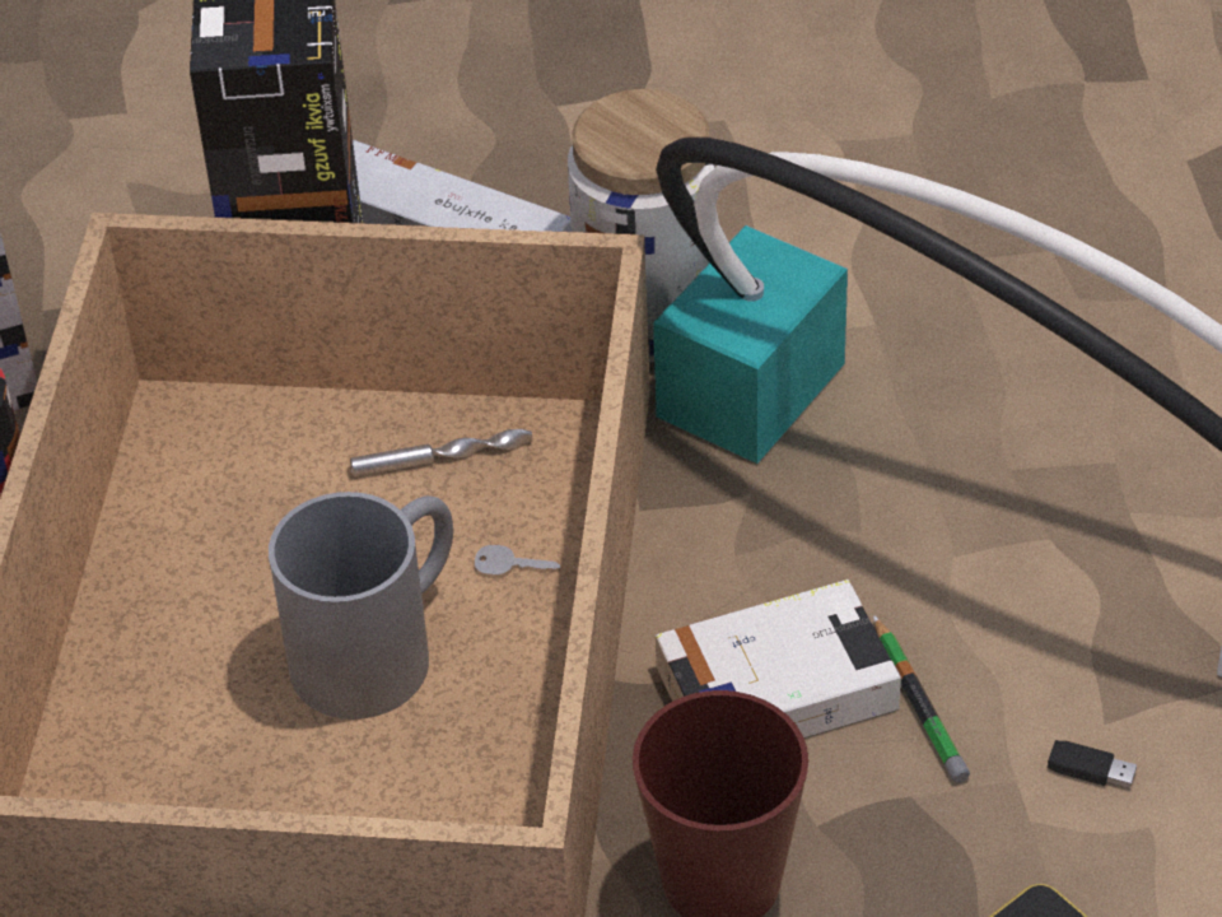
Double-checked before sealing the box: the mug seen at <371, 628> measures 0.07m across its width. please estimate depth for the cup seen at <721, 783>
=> 1.37m
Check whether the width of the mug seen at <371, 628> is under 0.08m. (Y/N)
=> Y
